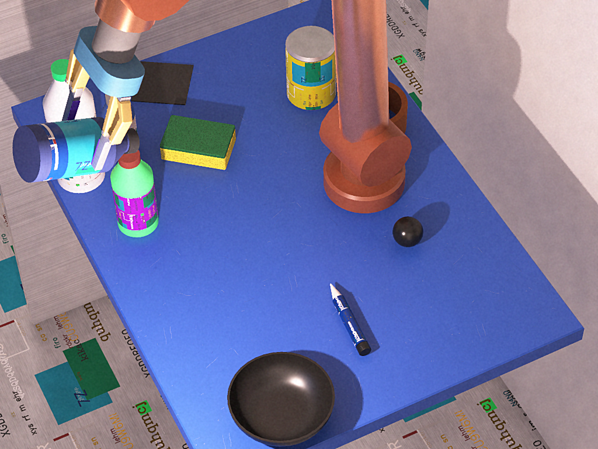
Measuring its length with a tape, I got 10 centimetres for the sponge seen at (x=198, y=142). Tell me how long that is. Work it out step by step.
Physical span = 10.0 cm (as stated)
Answer: 10.0 cm
